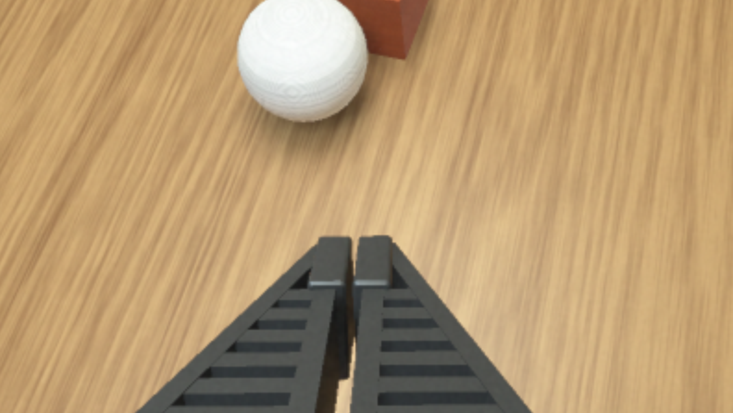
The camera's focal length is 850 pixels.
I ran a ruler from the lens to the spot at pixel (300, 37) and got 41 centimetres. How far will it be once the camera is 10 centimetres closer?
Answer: 31 centimetres.
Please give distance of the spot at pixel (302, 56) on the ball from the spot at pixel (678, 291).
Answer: About 21.2 centimetres.
